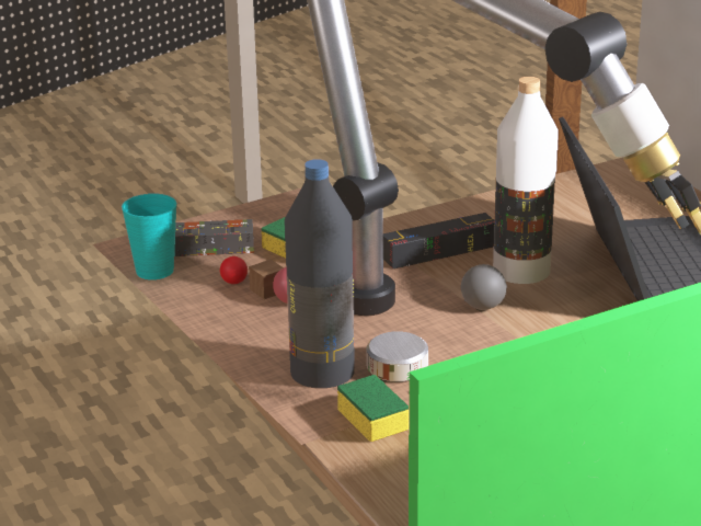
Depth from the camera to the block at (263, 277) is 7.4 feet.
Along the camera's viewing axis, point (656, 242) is 7.8 feet out.
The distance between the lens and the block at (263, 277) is 7.4 feet.
